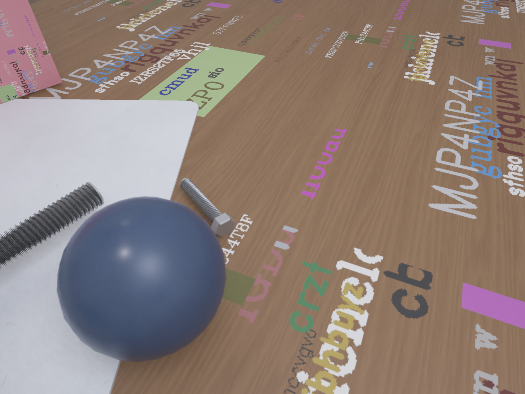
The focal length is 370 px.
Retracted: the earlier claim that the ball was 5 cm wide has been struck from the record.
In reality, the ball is 6.1 cm wide.
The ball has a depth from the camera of 12.5 cm.
